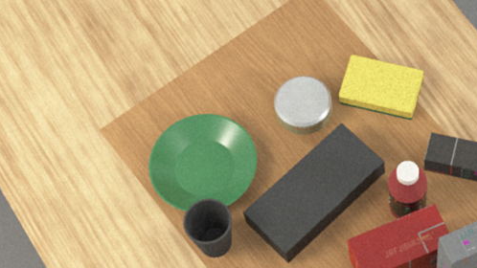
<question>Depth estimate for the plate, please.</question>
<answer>6.2 feet.</answer>
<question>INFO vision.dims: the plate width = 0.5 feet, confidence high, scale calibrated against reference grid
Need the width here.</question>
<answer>0.5 feet.</answer>
